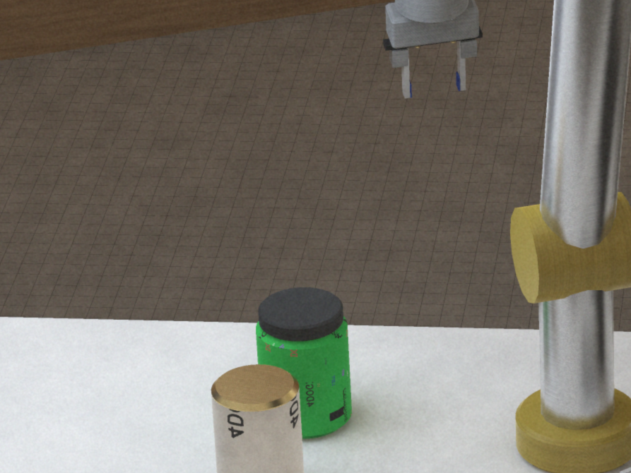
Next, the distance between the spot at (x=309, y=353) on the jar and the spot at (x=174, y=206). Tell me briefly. I'd say 1.79 meters.
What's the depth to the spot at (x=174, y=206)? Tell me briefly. Approximately 4.93 meters.
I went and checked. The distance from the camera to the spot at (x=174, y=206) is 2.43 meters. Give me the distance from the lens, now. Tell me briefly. The stated value is 2.43 meters.
